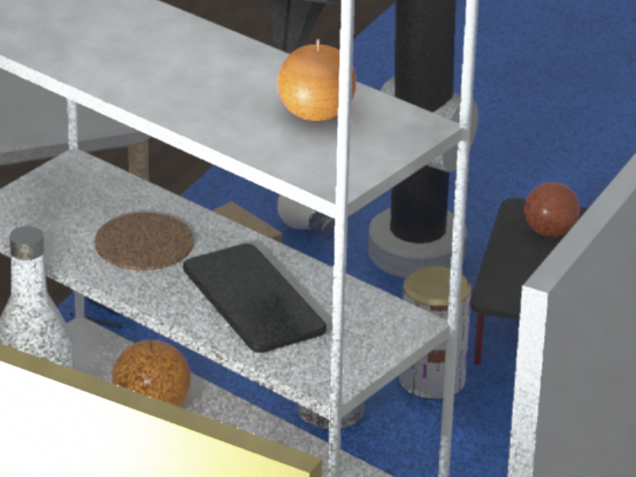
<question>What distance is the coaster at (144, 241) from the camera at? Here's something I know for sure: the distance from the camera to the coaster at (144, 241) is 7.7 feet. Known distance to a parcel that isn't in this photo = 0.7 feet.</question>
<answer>7.7 feet.</answer>
